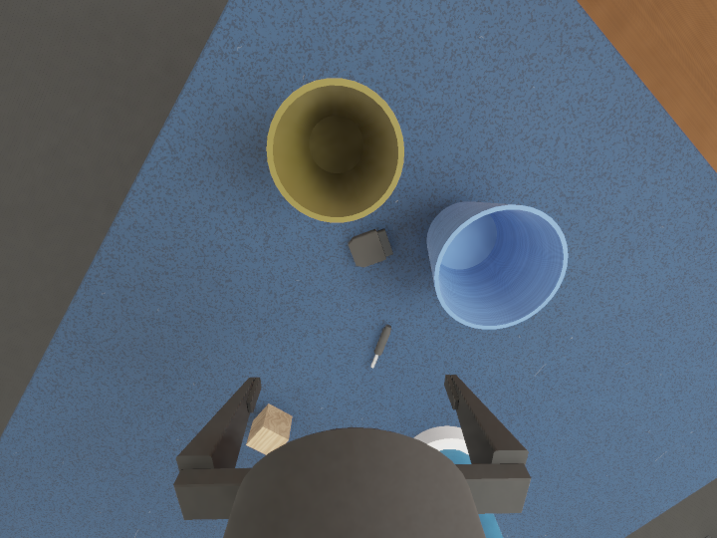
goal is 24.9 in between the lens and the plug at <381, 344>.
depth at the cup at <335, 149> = 10.5 in.
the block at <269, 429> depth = 13.3 in.
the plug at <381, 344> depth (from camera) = 13.1 in.
